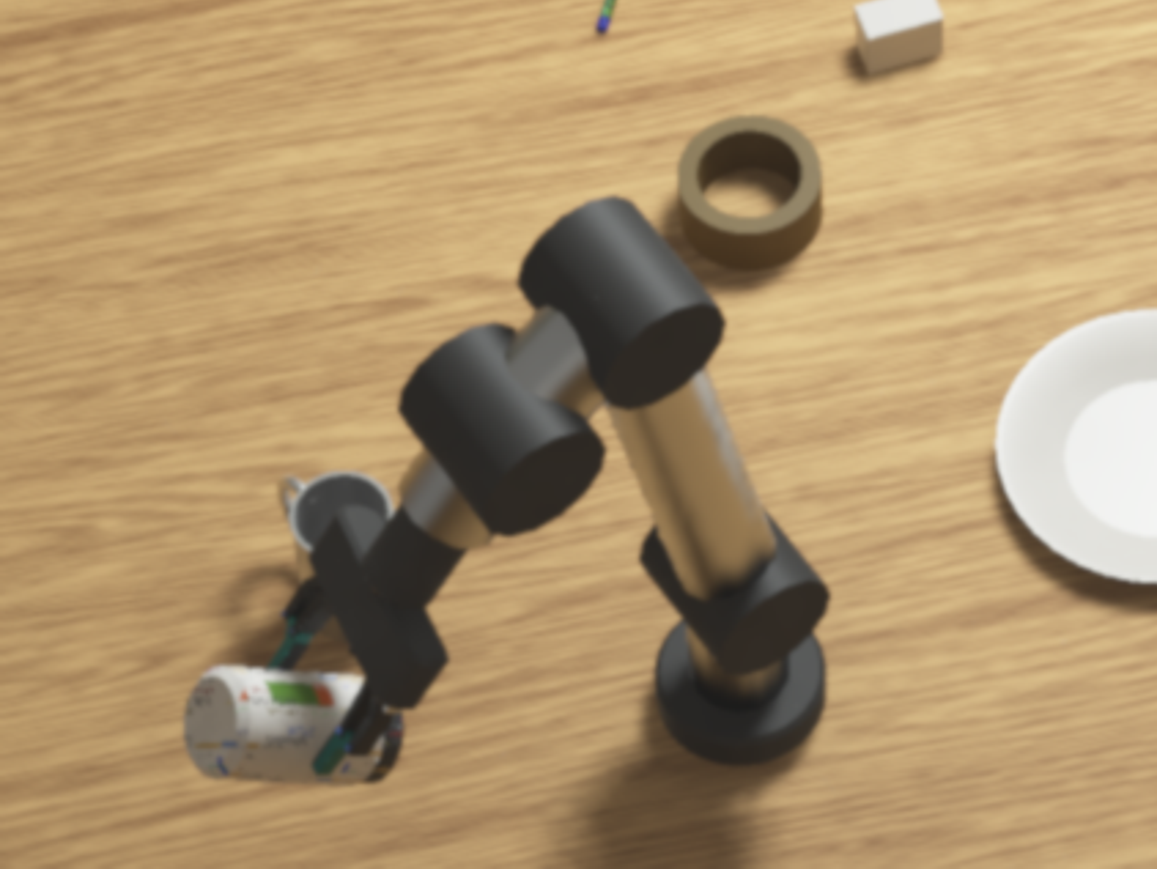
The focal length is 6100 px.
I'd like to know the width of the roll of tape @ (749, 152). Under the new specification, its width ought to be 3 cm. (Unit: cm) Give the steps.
Distance ~ 436.8 cm
Edge pixels: (678, 193), (821, 193)
Size in the image = 821 - 678 = 143 px
Real size = distance * size in the image / focal length = 436.8 * 143 / 6100 = 10.2 cm
